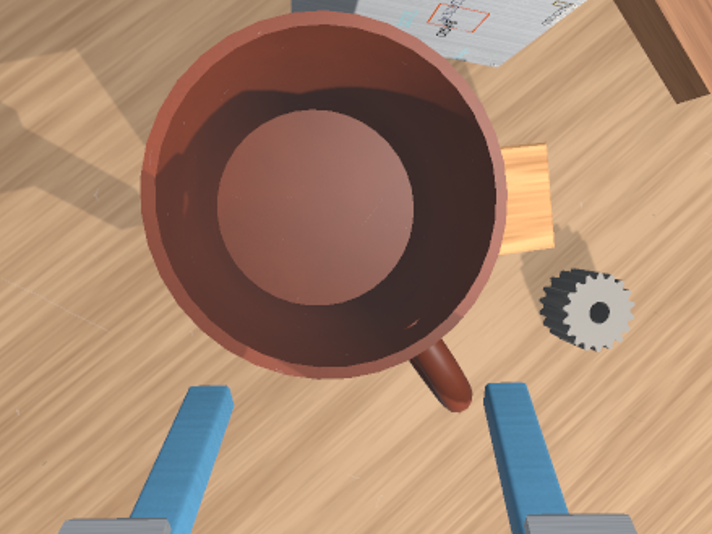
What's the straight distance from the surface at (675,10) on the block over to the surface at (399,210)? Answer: 14.4 centimetres
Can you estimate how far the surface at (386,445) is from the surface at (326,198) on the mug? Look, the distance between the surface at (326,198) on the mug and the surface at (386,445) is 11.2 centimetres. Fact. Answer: 11.2 centimetres
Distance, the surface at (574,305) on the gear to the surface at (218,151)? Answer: 15.3 centimetres
